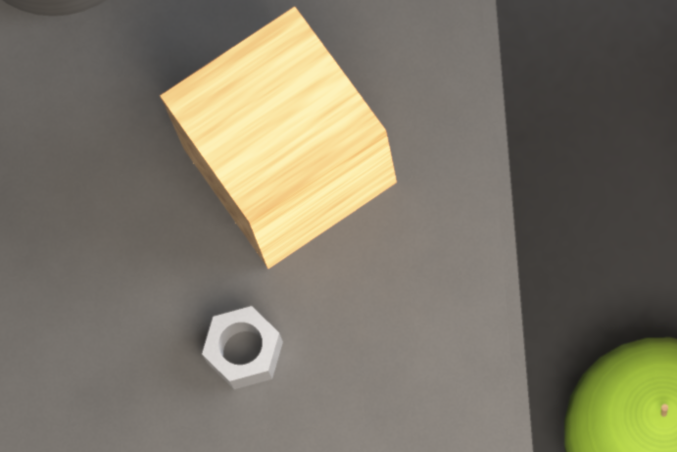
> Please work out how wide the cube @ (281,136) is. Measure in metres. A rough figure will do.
0.05
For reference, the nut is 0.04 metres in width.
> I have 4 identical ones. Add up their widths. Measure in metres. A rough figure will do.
0.16
